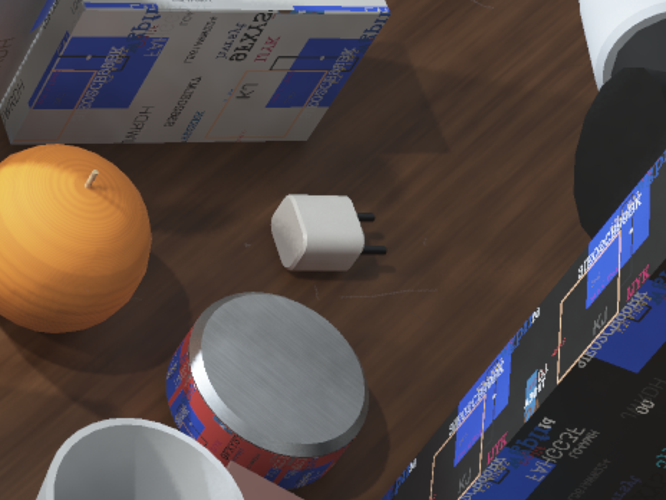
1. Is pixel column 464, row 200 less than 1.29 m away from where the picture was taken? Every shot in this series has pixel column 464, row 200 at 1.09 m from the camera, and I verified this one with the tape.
Yes.
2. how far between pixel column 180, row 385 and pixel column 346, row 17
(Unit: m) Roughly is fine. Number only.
0.15
